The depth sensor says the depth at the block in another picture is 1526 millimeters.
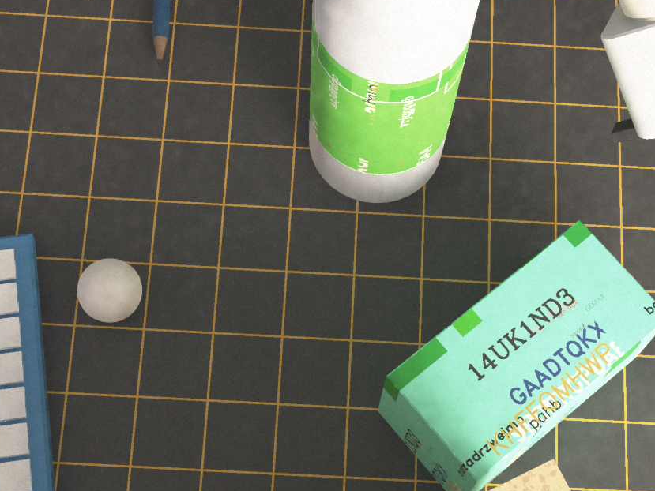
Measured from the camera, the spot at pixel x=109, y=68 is 819 millimeters away.
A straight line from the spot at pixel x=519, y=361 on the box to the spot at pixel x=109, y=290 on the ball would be 215 millimeters long.
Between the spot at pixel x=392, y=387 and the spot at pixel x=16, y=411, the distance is 196 millimeters.
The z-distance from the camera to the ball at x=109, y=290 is 739 millimeters.
